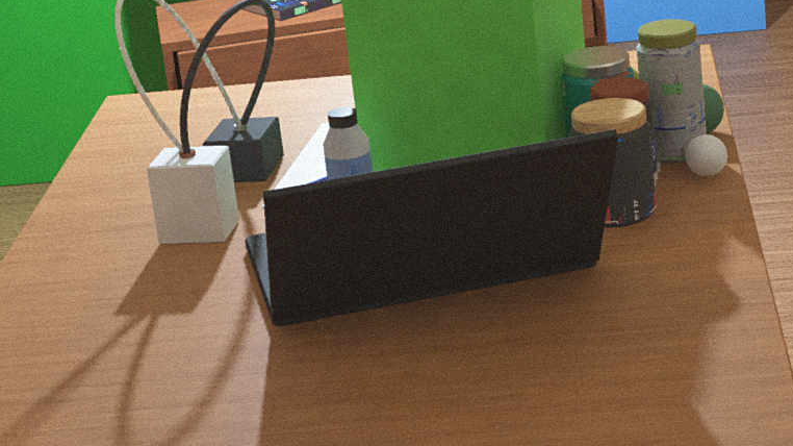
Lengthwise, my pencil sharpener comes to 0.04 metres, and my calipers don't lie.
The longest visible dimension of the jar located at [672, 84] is 0.15 metres.
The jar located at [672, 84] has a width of 0.06 metres.
